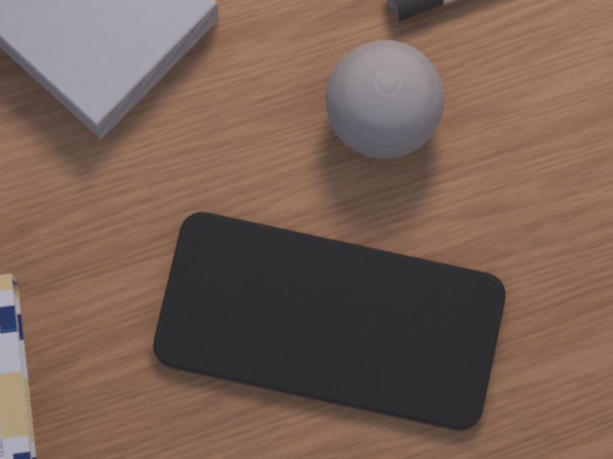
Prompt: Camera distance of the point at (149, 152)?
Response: Its depth is about 98 centimetres.

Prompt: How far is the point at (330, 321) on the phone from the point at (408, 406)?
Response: It comes to 5 centimetres.

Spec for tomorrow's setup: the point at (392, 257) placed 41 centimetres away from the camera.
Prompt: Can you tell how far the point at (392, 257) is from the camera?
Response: Depth: 96 centimetres.

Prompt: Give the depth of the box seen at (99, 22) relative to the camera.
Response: It's about 97 centimetres away.

